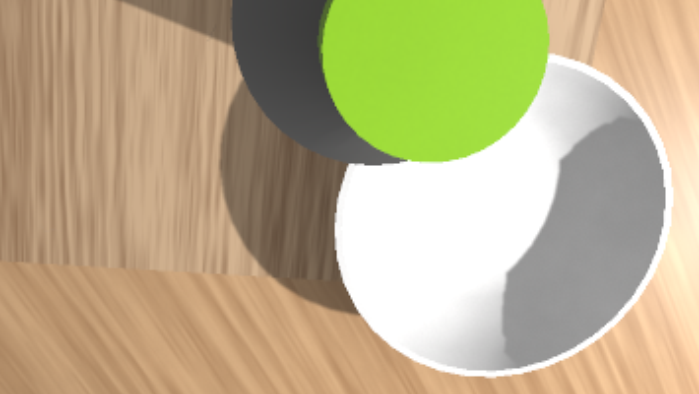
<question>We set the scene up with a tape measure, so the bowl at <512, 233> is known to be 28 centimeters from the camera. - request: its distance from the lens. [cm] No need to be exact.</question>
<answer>28 centimeters</answer>
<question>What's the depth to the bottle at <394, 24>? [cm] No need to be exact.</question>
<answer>About 7 centimeters</answer>
